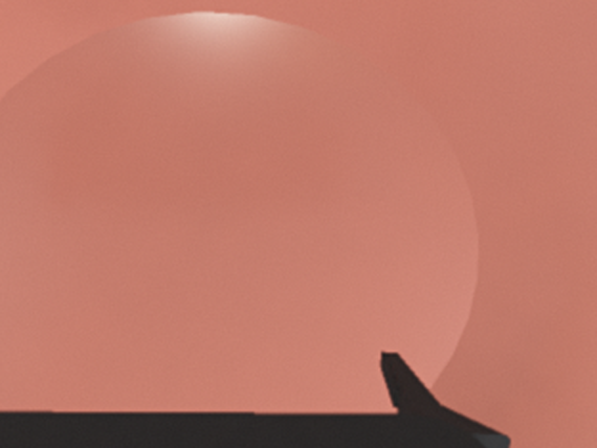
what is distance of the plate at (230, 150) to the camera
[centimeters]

19.2cm.

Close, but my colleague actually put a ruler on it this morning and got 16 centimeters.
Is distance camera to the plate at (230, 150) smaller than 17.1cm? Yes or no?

Yes.

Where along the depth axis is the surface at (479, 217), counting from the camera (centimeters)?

17.2cm.

